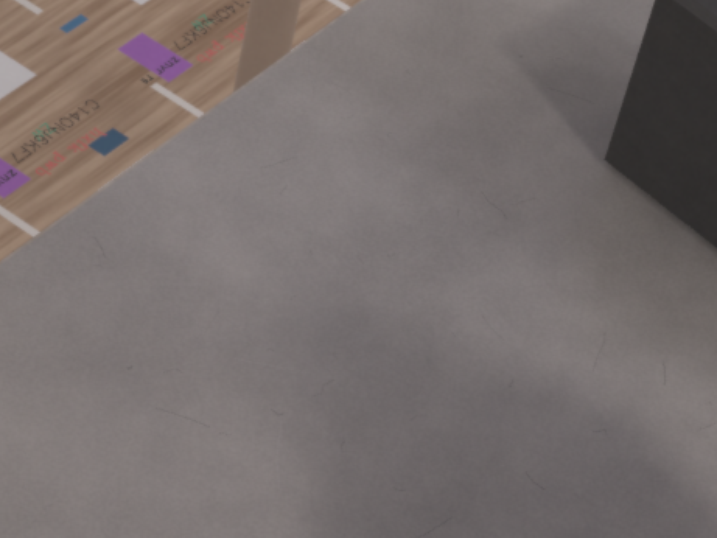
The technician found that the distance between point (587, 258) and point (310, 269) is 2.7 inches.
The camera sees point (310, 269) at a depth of 26.4 inches.
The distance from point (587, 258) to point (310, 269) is 2.7 inches.
